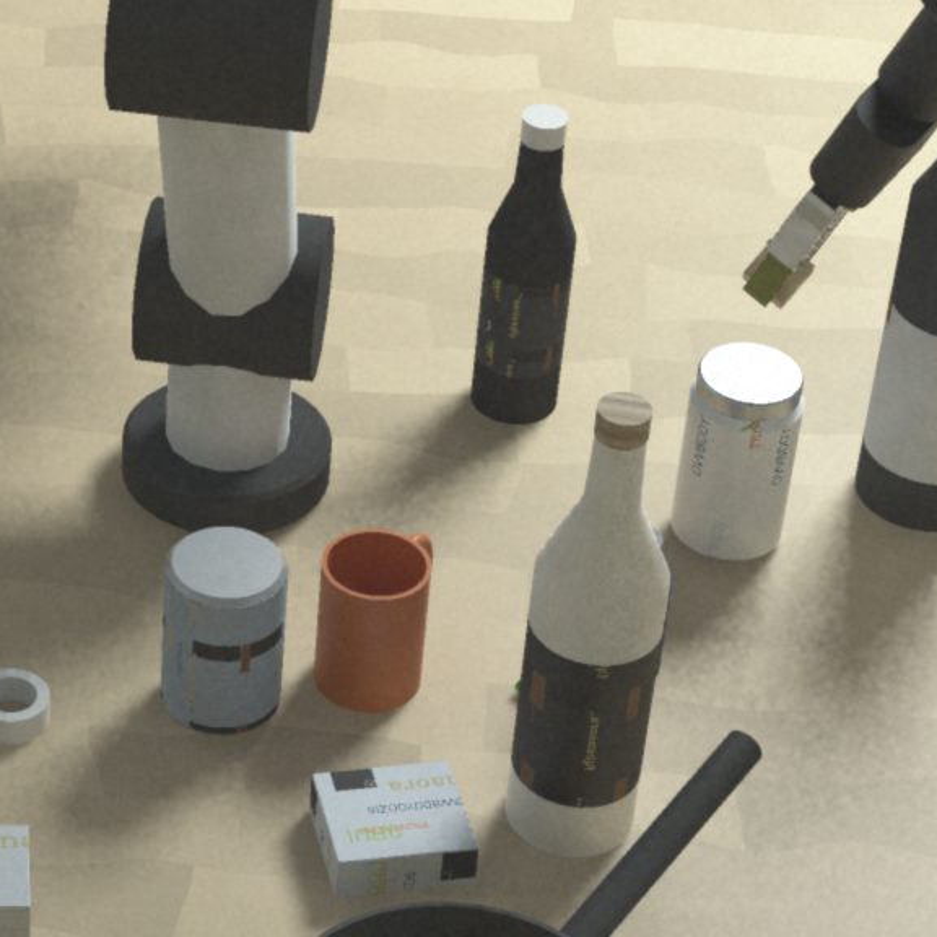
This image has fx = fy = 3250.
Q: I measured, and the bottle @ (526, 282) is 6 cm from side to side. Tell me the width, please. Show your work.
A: Actual size = 6.0 cm (given)
Answer: 6.0 cm
